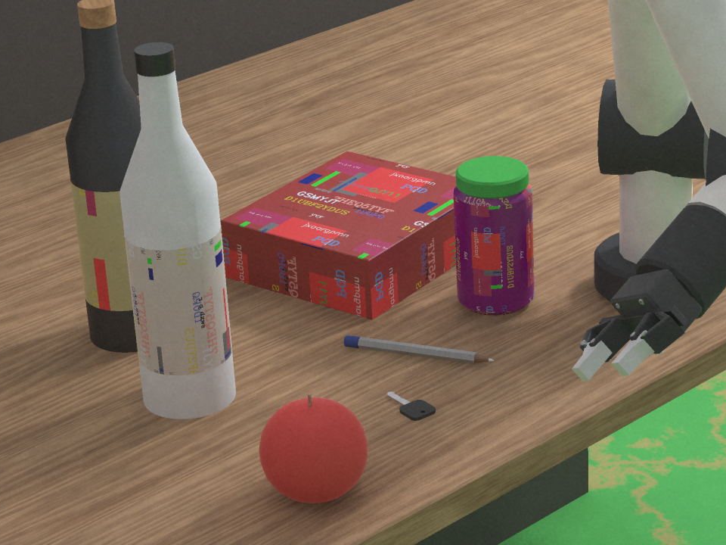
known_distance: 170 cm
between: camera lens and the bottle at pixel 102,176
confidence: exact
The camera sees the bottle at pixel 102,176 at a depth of 170 cm.
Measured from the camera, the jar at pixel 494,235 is 176 cm away.
